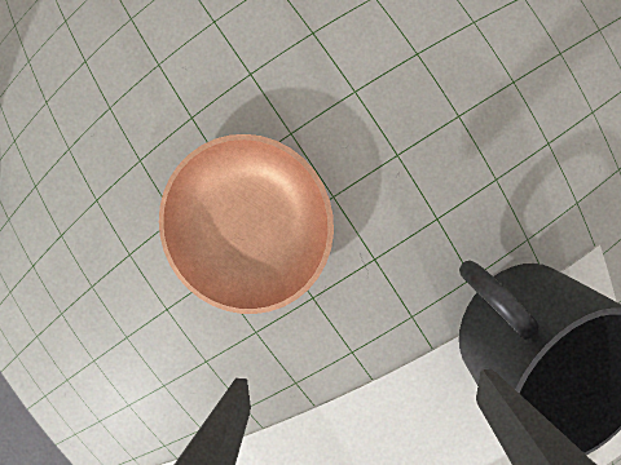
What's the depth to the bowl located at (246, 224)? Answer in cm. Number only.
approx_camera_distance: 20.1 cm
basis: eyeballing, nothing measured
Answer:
22.2
